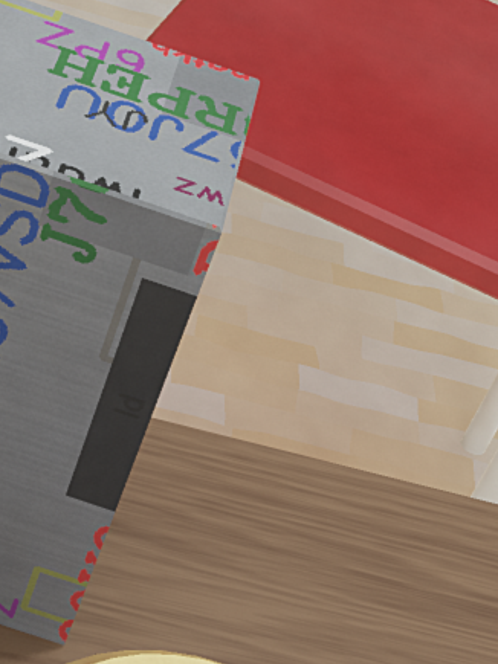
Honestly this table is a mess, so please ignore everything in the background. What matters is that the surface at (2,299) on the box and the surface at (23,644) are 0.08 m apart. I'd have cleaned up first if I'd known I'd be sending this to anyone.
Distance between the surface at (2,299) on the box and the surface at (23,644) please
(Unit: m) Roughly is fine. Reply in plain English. Straight line: 0.08 m.
